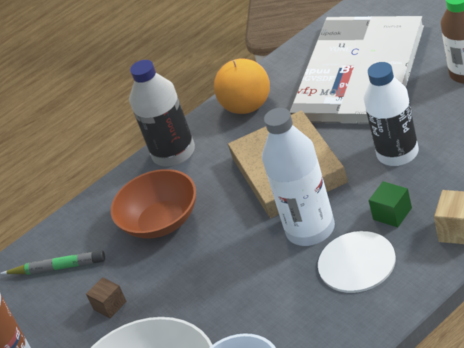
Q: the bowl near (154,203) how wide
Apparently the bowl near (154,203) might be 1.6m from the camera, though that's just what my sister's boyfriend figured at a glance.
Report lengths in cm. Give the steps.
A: Distance from the camera: about 149.2 cm
Edge pixels: (116, 223), (194, 184)
Size in the image = sqrt((194 - 116)^2 + (223 - 184)^2) = 87 px
Focal length: about 1190 px
Real size = distance from the camera * size in the image / focal length = 149.2 * 87 / 1190 = 10.9 cm
